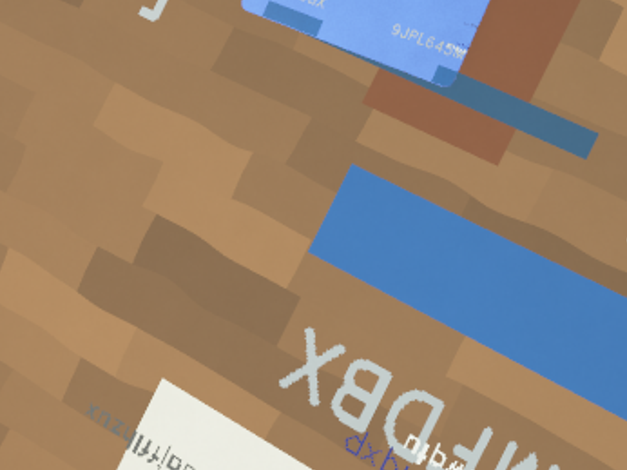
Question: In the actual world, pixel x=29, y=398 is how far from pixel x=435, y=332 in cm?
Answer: A string stretched from pixel x=29, y=398 to pixel x=435, y=332 would measure 15.6 cm.

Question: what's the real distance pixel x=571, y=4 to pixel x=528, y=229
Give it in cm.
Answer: The 3D distance between pixel x=571, y=4 and pixel x=528, y=229 comes to 7.7 cm.

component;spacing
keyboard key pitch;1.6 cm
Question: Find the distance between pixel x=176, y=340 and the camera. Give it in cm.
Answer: Pixel x=176, y=340 sits 36.2 cm from the camera.

